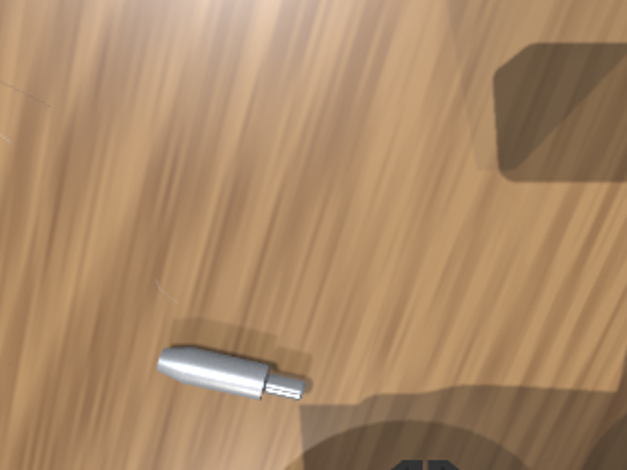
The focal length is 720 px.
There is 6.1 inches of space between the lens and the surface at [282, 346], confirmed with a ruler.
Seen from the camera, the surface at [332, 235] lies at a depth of 5.7 inches.
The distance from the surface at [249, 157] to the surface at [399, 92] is 1.2 inches.
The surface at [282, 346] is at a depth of 6.1 inches.
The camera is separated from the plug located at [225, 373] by 5.9 inches.
